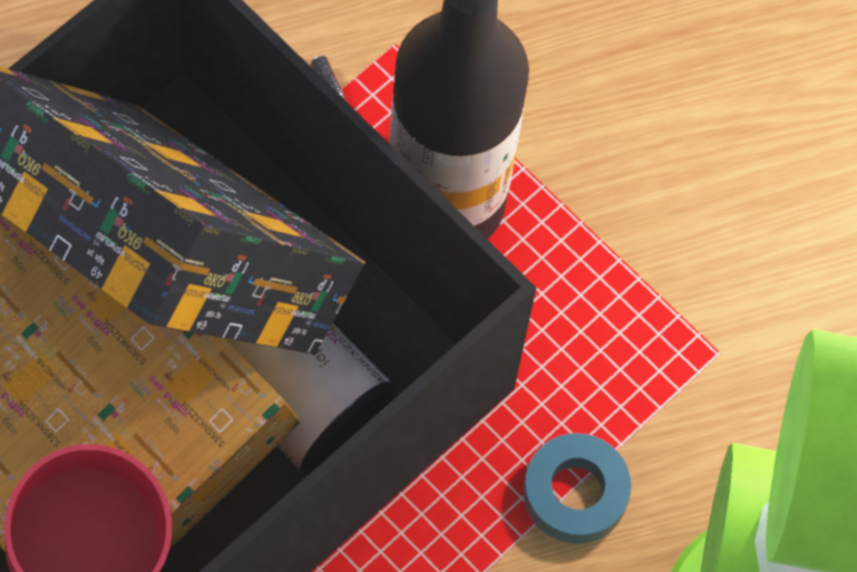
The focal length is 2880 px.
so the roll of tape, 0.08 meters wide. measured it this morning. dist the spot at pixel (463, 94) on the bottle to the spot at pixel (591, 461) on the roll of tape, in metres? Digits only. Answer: 0.33
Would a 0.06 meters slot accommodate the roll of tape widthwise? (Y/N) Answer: N
